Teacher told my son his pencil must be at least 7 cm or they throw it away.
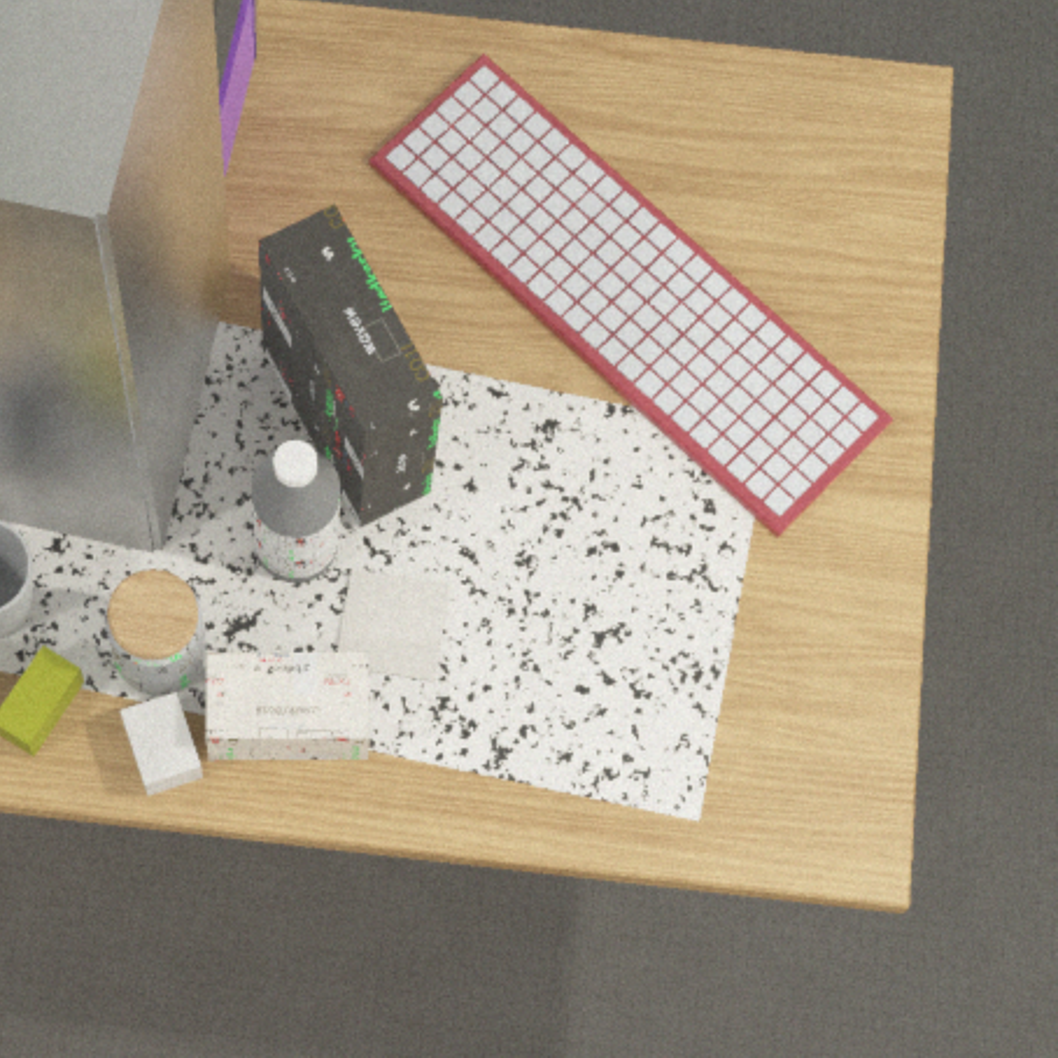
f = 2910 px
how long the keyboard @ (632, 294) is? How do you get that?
Depth: about 224.6 cm
Opposite edges: (427, 106), (835, 478)
Size in pixels = sqrt((835 - 427)^2 + (478 - 106)^2) = 552 px
True size = depth * size in pixels / focal length = 224.6 * 552 / 2910 = 42.6 cm
